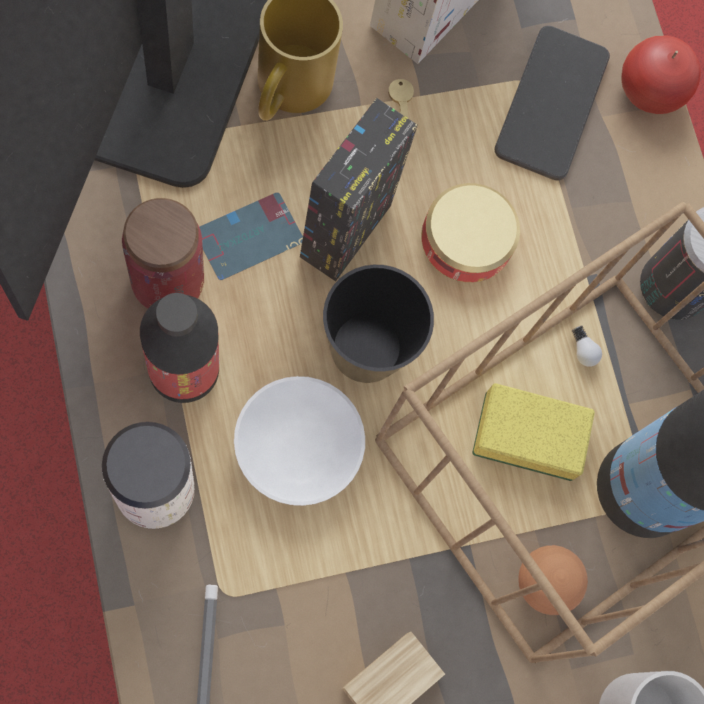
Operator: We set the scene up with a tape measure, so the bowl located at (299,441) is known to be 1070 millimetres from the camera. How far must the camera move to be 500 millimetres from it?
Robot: 570 millimetres
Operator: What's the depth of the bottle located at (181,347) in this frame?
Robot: 946 millimetres
